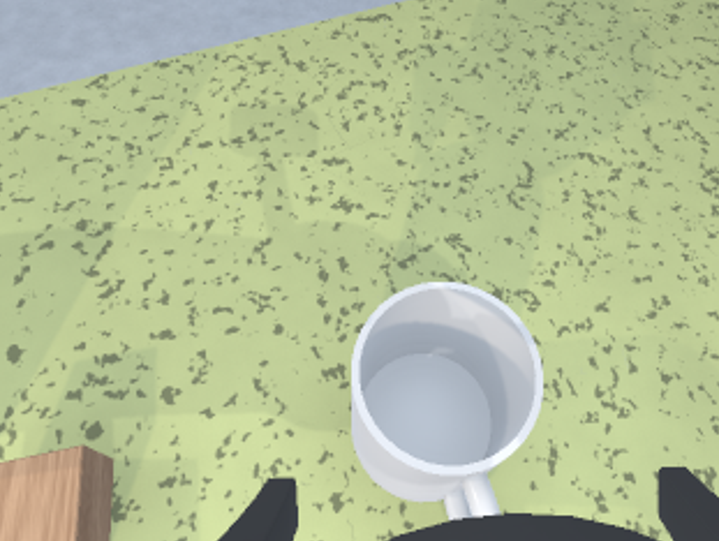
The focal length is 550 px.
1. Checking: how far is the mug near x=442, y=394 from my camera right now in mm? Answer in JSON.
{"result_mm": 285}
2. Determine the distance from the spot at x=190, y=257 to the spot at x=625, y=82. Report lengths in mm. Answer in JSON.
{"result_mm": 337}
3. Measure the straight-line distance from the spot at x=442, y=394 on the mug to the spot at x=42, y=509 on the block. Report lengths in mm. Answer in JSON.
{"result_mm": 169}
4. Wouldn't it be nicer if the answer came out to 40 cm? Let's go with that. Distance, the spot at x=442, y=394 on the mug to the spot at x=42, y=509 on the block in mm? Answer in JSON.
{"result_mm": 169}
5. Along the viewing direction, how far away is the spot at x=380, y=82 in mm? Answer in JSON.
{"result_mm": 389}
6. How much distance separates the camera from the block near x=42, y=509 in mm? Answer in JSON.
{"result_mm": 236}
